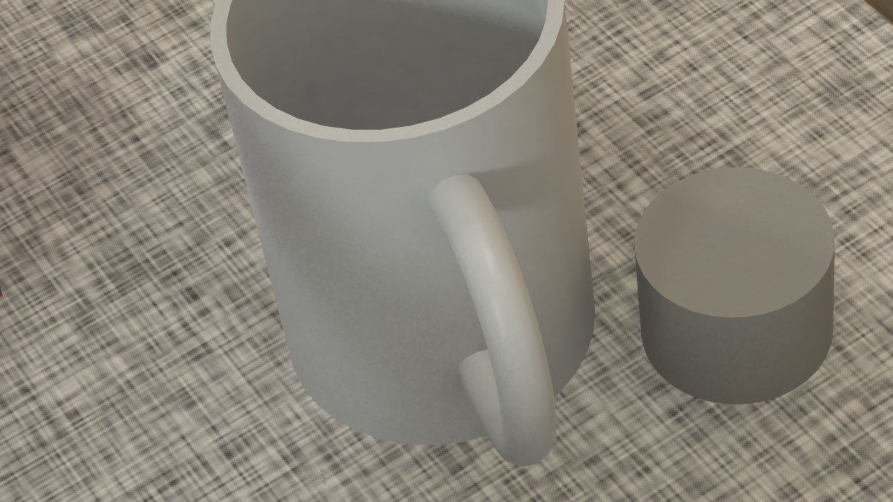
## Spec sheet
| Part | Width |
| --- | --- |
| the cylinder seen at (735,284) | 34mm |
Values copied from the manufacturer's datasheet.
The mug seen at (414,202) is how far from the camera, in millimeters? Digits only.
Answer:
382
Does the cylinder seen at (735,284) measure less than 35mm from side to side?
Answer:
Yes.
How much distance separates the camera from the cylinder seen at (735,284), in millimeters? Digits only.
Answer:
416
